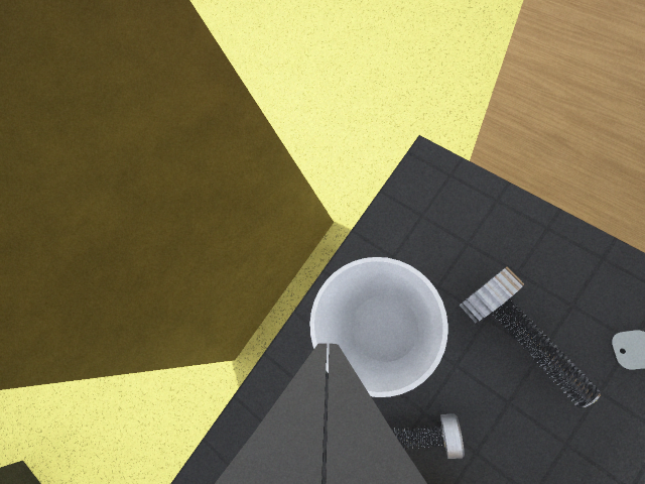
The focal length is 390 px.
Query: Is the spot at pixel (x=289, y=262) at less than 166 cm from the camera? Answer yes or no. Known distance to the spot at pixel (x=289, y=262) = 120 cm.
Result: yes
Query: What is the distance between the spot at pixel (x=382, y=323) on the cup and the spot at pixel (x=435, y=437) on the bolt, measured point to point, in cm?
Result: Straight line: 9.3 cm.
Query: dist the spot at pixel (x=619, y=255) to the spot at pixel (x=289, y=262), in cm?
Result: I get 95.6 cm.
